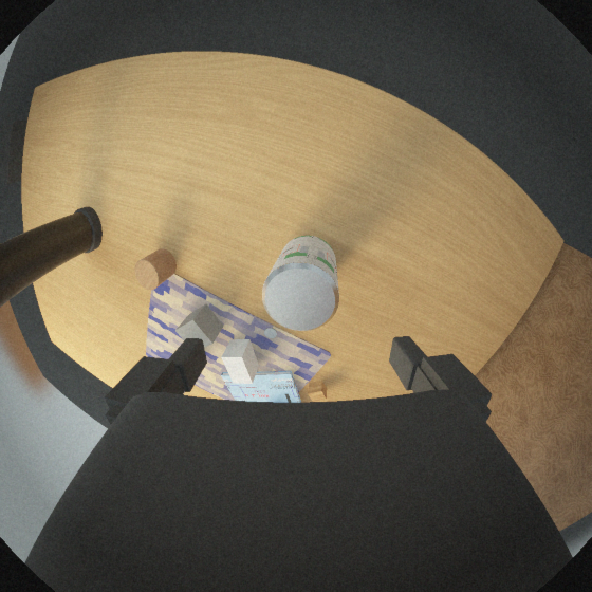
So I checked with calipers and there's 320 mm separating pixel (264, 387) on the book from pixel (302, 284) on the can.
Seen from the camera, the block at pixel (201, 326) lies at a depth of 360 mm.
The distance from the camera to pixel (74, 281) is 427 mm.
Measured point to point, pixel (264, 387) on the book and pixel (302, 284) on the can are 320 mm apart.
